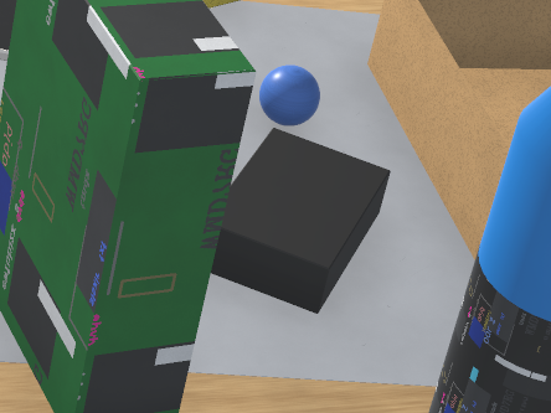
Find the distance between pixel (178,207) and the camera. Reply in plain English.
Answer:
The distance between the lens and pixel (178,207) is 109.2 centimeters.
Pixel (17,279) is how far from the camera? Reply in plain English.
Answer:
Pixel (17,279) is at a depth of 120.5 centimeters.
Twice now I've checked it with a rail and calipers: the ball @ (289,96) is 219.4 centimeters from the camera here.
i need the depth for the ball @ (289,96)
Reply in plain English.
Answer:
The depth of the ball @ (289,96) is 219.4 centimeters.
